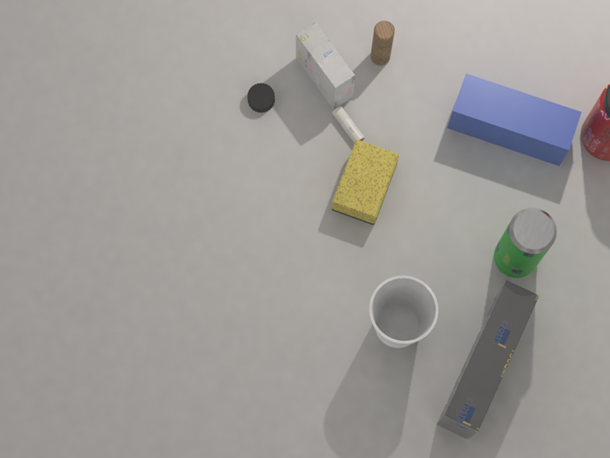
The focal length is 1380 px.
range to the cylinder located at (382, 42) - 165 centimeters
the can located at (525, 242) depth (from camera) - 153 centimeters
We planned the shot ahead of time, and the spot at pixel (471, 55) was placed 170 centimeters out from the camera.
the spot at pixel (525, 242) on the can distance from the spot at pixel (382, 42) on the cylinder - 30 centimeters
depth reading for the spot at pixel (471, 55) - 170 centimeters
